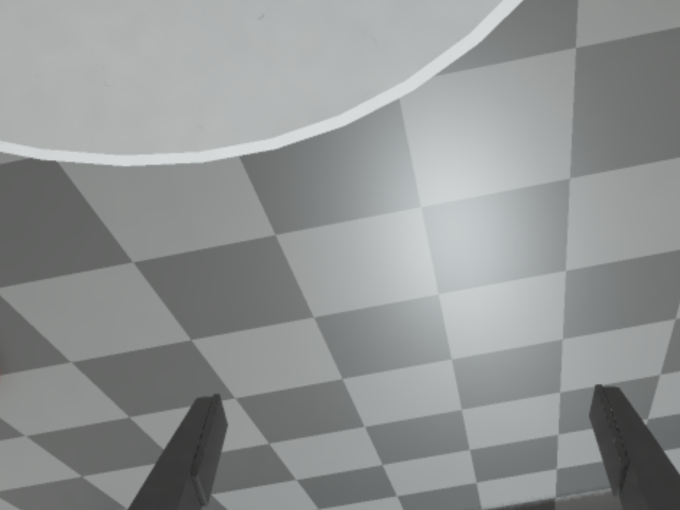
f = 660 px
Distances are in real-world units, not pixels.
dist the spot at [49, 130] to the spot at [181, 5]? roughly 40 millimeters
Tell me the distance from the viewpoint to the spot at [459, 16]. roughly 130 millimeters
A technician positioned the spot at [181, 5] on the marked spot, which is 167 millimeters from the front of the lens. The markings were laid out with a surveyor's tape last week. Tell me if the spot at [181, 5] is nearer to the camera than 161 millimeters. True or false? false
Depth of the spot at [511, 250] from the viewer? roughly 275 millimeters
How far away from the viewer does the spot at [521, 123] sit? roughly 223 millimeters
